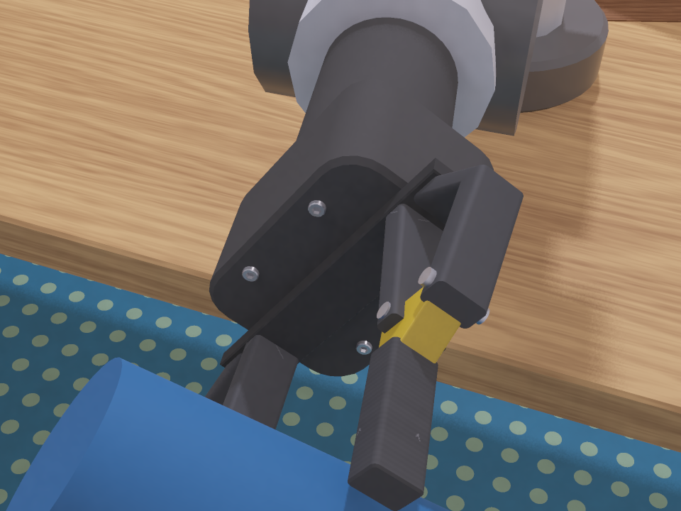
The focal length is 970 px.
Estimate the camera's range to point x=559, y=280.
The camera is 48 centimeters from point x=559, y=280.
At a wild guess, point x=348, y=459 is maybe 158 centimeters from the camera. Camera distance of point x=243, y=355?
Close to 30 centimeters.
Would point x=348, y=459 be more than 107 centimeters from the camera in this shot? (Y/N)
Y.
